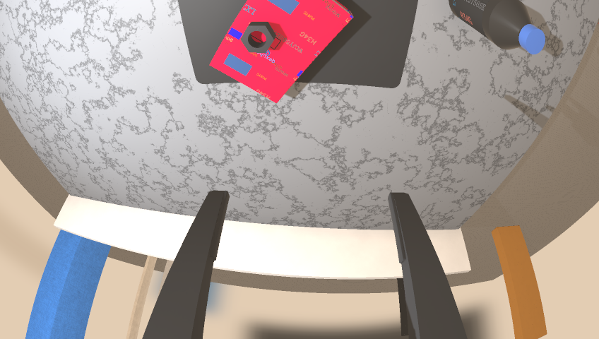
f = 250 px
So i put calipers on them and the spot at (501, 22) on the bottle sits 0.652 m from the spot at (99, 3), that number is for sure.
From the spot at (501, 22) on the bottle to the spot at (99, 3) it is 0.652 m.
